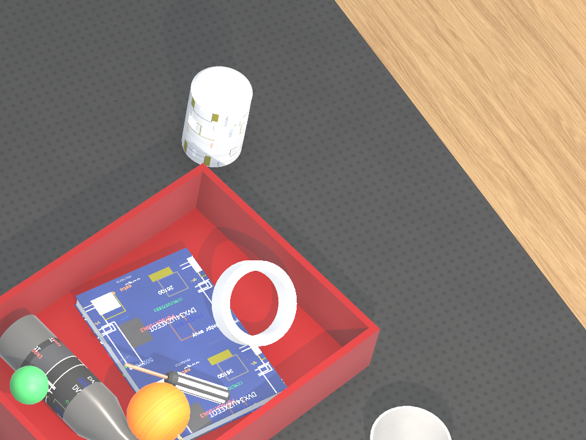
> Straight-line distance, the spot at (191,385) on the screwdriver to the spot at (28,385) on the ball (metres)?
0.18 metres
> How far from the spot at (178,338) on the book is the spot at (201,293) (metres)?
0.07 metres
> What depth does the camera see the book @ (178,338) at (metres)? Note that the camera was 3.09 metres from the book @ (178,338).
3.09 metres
